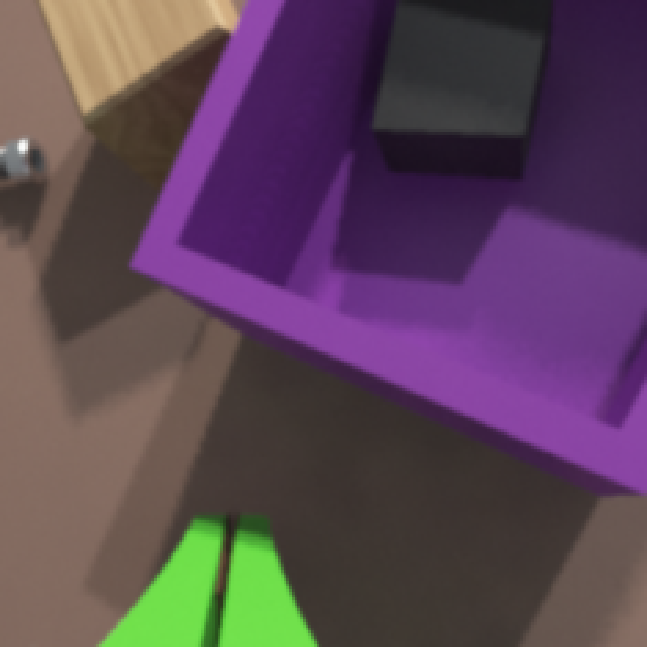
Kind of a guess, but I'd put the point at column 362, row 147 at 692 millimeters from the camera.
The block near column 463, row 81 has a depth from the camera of 156 millimeters.
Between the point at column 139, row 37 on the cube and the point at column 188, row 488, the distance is 104 millimeters.
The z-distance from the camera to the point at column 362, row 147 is 182 millimeters.
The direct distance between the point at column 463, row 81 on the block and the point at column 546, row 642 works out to 119 millimeters.
